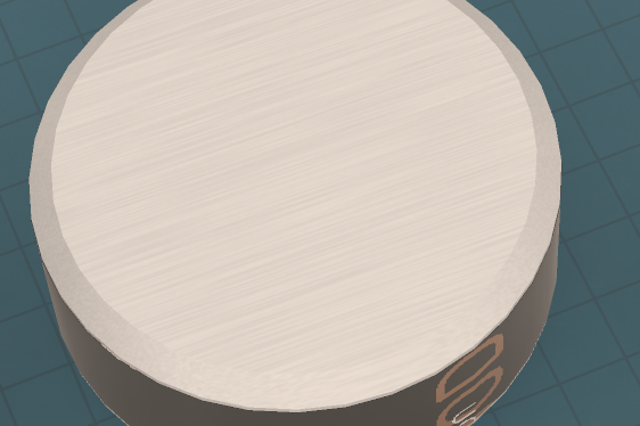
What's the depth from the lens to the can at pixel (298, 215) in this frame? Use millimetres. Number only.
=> 465
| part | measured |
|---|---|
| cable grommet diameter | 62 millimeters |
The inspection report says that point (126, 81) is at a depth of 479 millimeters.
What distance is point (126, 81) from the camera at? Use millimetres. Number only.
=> 479
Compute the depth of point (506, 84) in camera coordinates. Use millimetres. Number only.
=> 476
